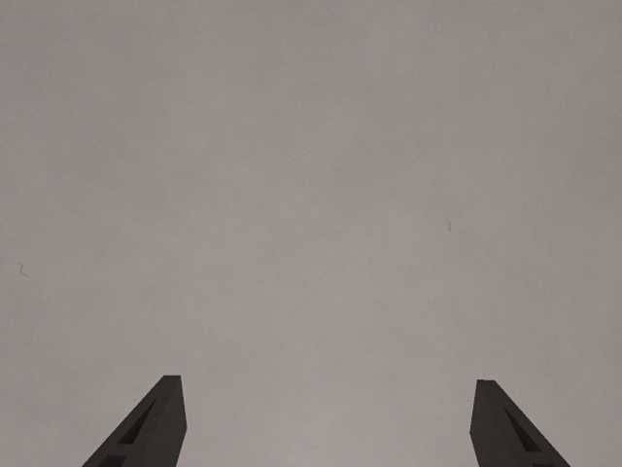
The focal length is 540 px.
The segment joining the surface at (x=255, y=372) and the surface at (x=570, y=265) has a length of 0.139 metres.
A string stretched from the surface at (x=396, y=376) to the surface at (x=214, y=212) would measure 0.106 metres.
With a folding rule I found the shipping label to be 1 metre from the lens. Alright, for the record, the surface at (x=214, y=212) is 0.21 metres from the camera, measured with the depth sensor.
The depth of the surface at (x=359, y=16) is 0.178 metres.
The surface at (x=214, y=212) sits 0.21 metres from the camera.
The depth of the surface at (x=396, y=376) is 0.236 metres.
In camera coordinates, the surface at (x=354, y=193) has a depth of 0.203 metres.
